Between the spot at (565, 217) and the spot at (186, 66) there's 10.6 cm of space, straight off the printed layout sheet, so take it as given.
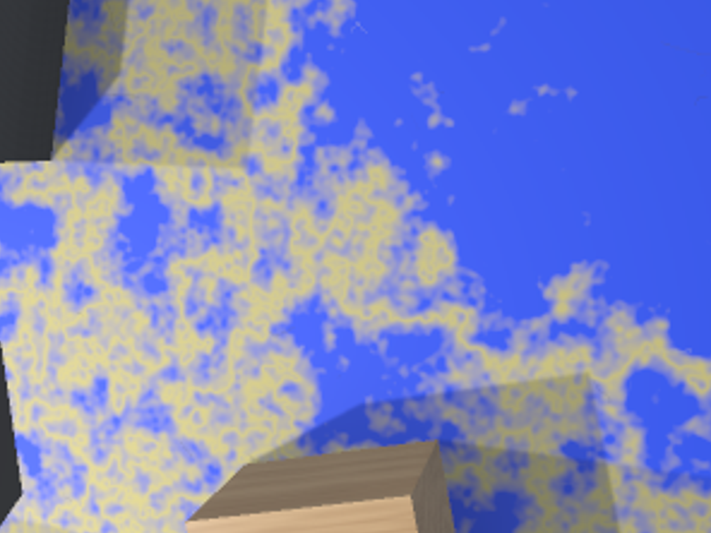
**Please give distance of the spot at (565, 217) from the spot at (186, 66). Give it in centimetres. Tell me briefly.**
I get 10.6 cm.

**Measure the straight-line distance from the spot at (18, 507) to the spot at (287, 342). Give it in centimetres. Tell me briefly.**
9.3 cm

